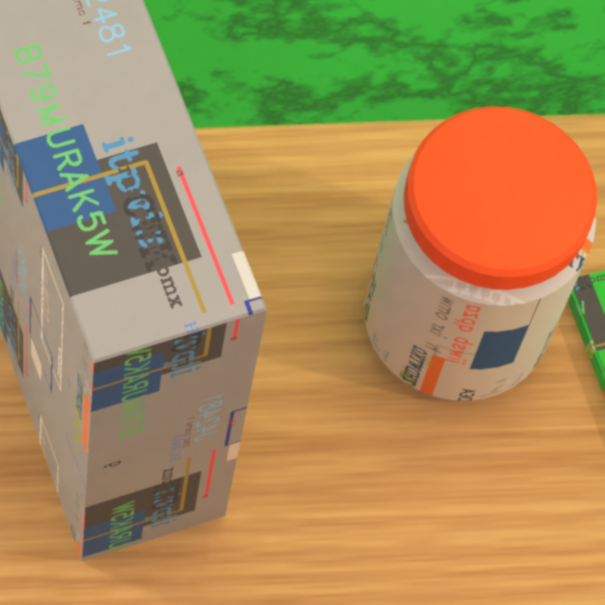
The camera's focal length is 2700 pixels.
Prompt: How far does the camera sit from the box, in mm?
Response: 861 mm.

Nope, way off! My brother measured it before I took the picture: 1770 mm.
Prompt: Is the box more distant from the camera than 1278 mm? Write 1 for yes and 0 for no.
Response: 1

